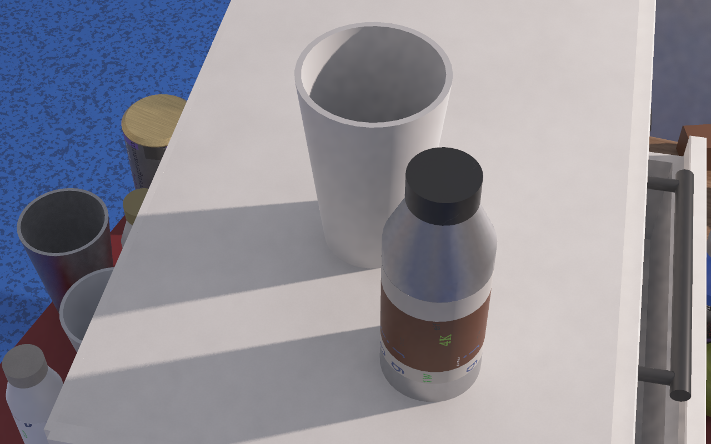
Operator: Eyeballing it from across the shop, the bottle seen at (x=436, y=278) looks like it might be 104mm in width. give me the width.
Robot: Probably around 46mm.
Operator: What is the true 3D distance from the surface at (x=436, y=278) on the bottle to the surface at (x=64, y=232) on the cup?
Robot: roughly 609mm
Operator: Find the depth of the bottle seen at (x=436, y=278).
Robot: It's about 459mm away.
